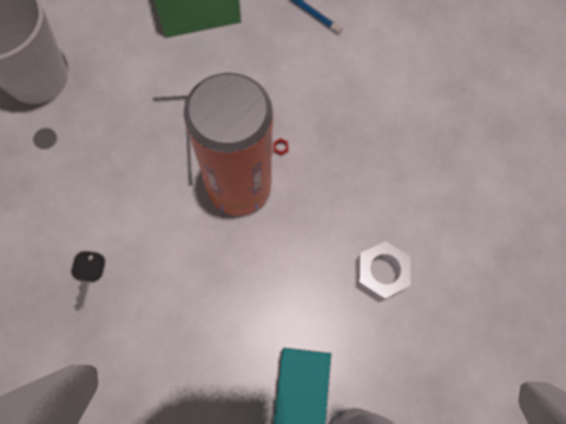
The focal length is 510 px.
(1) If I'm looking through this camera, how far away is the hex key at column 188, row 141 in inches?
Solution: ~17.2 in
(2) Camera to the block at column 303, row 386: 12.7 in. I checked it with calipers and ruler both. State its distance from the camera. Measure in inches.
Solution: 12.7 in
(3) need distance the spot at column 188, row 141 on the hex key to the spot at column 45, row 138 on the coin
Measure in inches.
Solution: ~4.3 in
